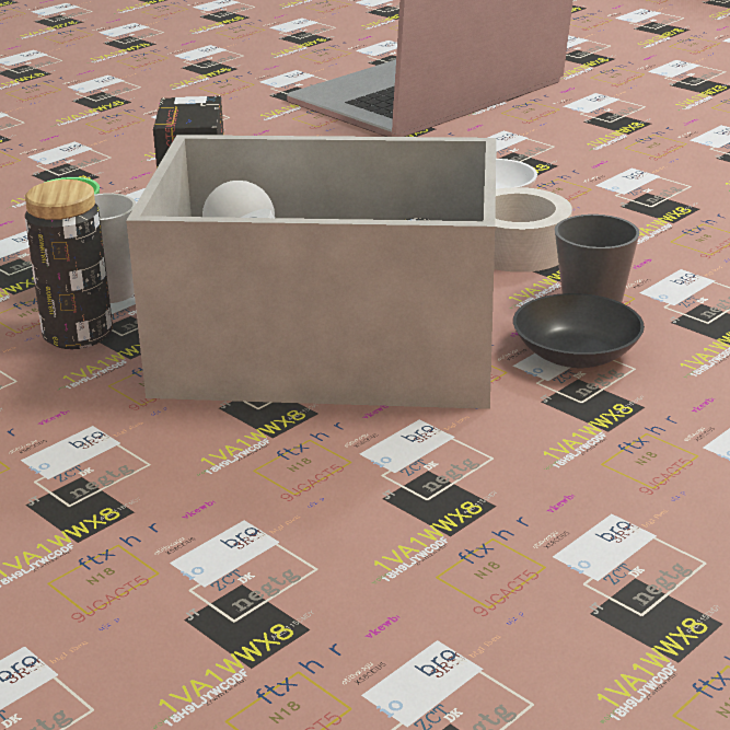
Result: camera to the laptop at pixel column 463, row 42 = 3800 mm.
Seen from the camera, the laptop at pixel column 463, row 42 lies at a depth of 3800 mm.
